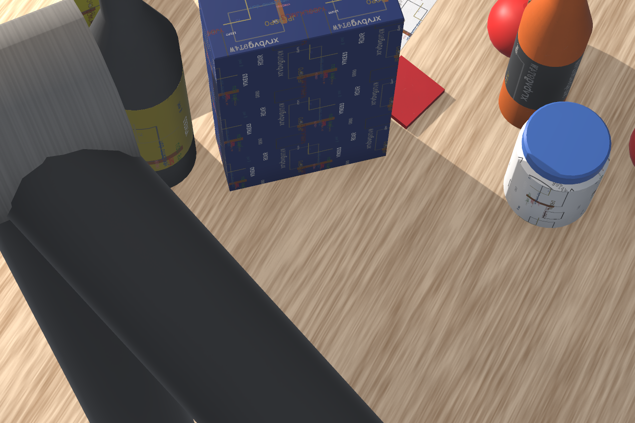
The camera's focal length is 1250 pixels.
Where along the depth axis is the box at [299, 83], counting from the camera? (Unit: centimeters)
99.7 centimeters
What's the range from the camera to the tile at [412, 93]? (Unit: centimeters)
118 centimeters
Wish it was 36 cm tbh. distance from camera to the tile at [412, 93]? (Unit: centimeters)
118 centimeters
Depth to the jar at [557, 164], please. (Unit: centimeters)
104.2 centimeters
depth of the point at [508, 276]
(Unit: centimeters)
110.9 centimeters
